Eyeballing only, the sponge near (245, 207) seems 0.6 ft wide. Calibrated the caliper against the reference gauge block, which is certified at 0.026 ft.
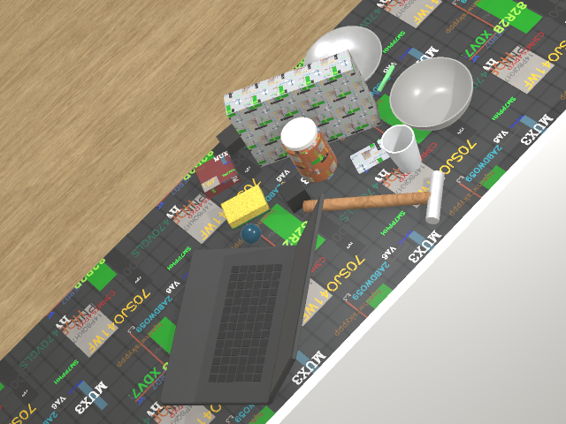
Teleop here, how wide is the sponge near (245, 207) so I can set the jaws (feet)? Width-wise, the sponge near (245, 207) comes in at 0.2 ft.
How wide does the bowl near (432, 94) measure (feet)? The bowl near (432, 94) measures 0.6 ft across.
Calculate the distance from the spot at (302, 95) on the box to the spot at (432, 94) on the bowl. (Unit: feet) The Euclidean distance from the spot at (302, 95) on the box to the spot at (432, 94) on the bowl measures 0.9 ft.
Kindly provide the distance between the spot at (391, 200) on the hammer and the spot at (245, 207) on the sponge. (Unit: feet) The segment joining the spot at (391, 200) on the hammer and the spot at (245, 207) on the sponge has a length of 1 ft.
